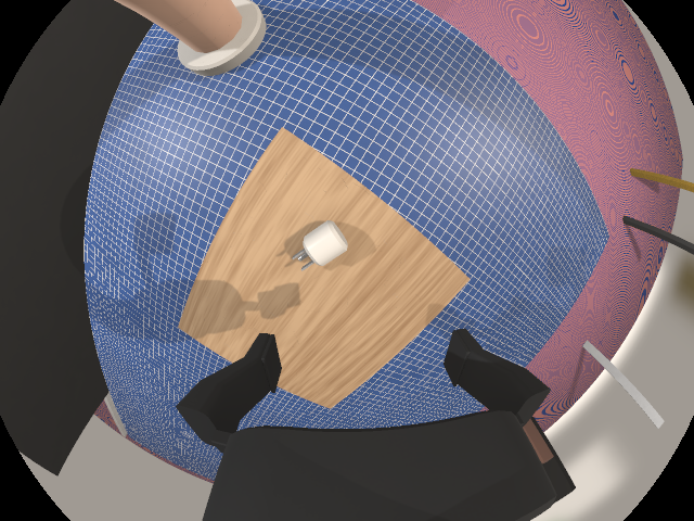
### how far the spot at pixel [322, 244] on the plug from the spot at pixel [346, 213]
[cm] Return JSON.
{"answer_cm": 4.3}

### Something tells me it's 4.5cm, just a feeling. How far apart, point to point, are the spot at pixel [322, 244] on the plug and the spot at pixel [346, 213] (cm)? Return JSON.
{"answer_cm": 4.3}

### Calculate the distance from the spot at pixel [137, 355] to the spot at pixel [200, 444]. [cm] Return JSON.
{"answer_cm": 31.3}

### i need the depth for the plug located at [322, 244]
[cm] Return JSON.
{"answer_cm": 18.5}

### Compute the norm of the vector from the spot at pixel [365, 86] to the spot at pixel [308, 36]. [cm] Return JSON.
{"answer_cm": 7.8}

